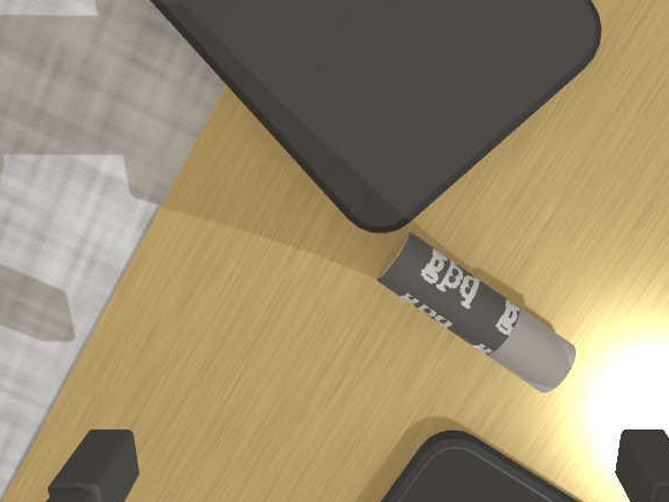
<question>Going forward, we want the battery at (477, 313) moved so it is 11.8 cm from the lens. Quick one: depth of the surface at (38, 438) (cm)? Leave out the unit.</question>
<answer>17.3</answer>
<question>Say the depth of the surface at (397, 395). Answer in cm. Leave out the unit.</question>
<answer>16.5</answer>
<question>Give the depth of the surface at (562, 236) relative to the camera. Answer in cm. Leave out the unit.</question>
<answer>15.6</answer>
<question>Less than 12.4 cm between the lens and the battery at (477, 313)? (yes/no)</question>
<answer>no</answer>
